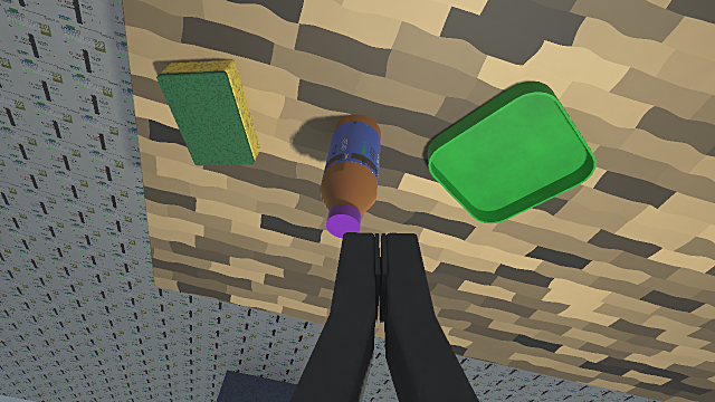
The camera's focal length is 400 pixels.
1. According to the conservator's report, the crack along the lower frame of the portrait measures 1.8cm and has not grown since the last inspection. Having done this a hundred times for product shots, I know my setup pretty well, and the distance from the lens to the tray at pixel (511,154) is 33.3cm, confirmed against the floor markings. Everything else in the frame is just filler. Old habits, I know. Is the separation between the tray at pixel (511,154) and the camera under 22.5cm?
nope
